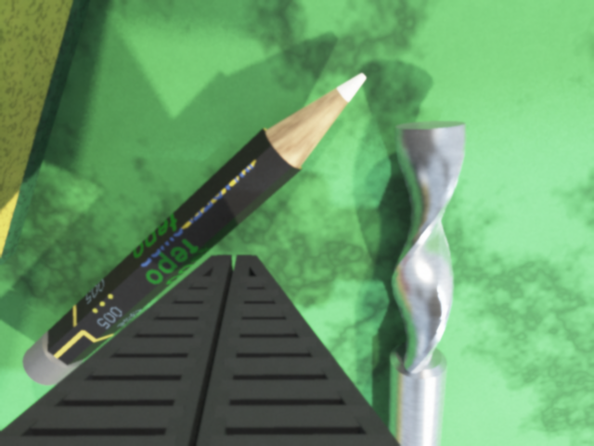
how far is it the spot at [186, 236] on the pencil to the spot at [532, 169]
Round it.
about 0.07 m
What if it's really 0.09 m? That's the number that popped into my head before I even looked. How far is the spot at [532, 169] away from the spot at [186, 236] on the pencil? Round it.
about 0.07 m
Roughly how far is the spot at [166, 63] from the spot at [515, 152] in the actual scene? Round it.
about 0.07 m
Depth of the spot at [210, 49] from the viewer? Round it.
about 0.09 m
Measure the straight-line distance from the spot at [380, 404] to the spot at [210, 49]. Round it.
about 0.1 m
